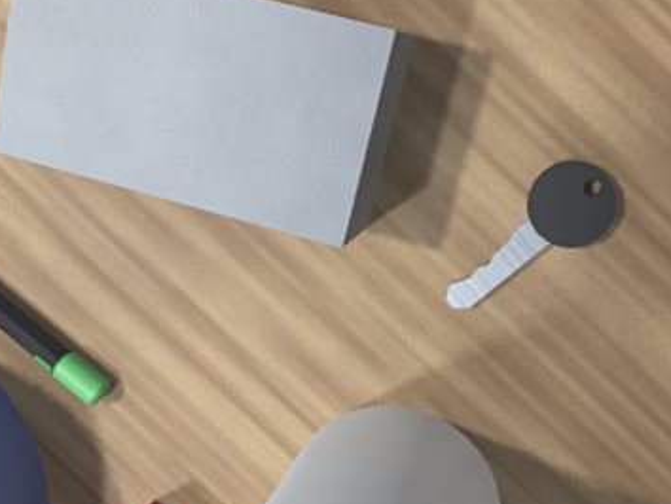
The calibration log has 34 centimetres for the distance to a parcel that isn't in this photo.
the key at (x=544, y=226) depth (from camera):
23 centimetres.
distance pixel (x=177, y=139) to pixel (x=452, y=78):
6.6 centimetres.
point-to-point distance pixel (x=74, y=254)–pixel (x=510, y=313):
11.4 centimetres.
